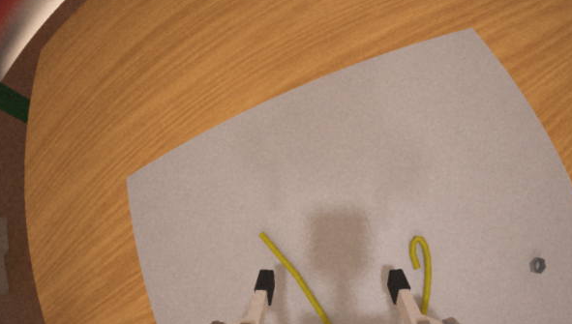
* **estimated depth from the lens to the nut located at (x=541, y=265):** 158 millimetres.
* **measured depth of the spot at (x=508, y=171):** 195 millimetres.
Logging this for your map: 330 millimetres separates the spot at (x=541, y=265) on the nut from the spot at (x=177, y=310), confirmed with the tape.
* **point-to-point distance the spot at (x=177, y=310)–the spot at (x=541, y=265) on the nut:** 330 millimetres.
